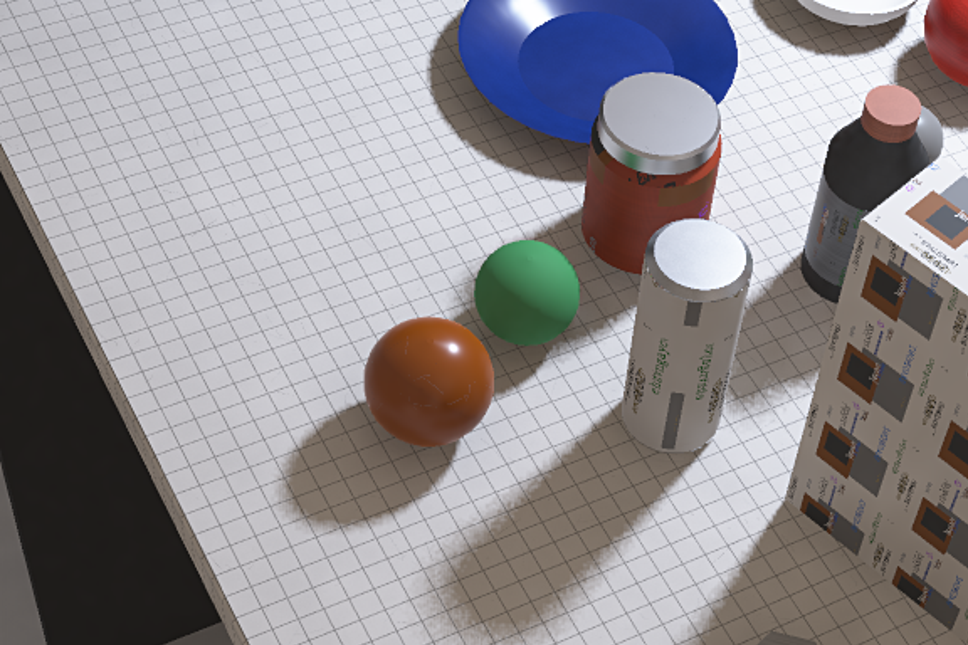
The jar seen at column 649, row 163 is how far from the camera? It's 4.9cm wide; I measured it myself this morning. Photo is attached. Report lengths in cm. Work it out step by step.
Physical size = 4.9 cm (from the question)
Endpoints: (588, 164), (715, 182)
Apparent size = sqrt((715 - 588)^2 + (182 - 164)^2) = 128 px
Focal length ≈ 2070 px
Distance from the camera = focal length * physical size / apparent size = 2070 * 4.9 / 128 = 79.2 cm
